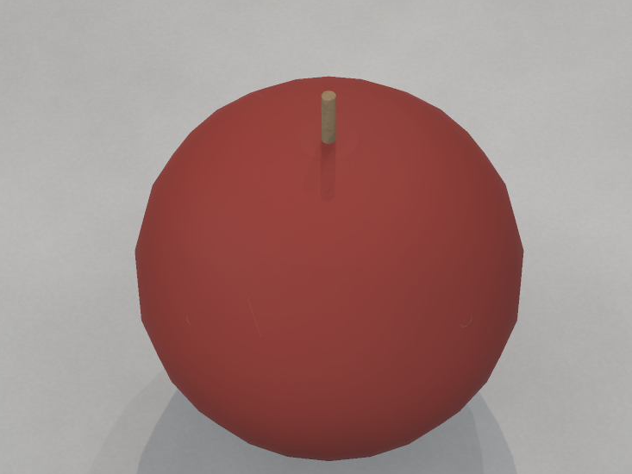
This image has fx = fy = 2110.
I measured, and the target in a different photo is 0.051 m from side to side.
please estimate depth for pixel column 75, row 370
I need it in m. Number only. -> 0.417
